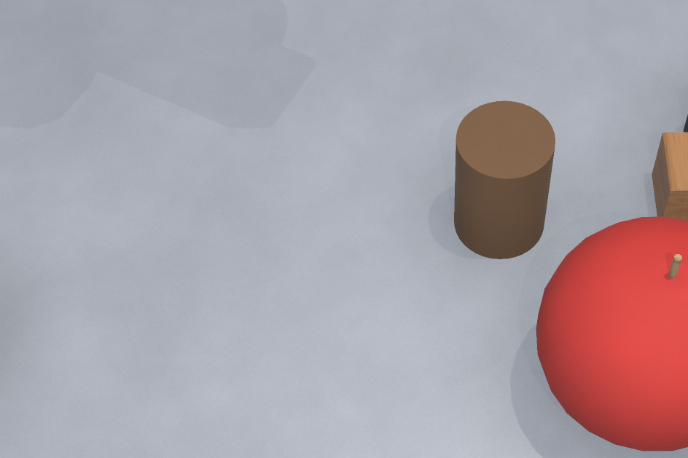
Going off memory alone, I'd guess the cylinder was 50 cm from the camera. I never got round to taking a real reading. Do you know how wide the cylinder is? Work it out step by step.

Distance ≈ 44.1 cm
Edges: (455, 179), (549, 181)
Size in pixels = sqrt((549 - 455)^2 + (181 - 179)^2) = 94 px
Focal length ≈ 1190 px
Actual size = distance * size in pixels / focal length = 44.1 * 94 / 1190 = 3.5 cm
